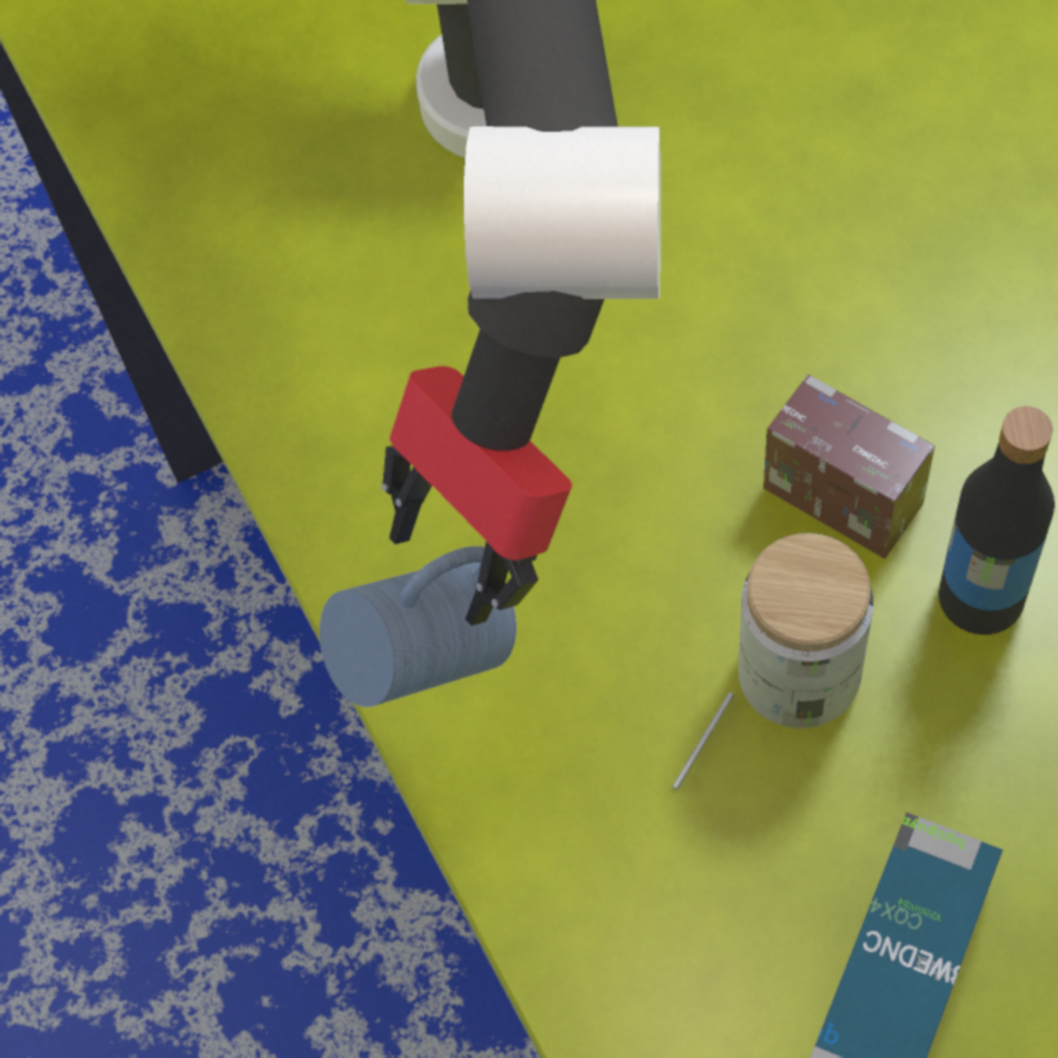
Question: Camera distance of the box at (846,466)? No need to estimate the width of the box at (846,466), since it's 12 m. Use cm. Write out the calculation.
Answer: 12 m can't be right, so I'll go by the picture.
Actual size ≈ 12.1 cm
Endpoints: (772, 422), (919, 508)
Size in pixels = √((919 − 772)² + (508 − 422)²) = 170 px
Focal length ≈ 2160 px
Depth = focal length × actual size ÷ size in pixels = 2160 × 12.1 ÷ 170 = 153.7 cm
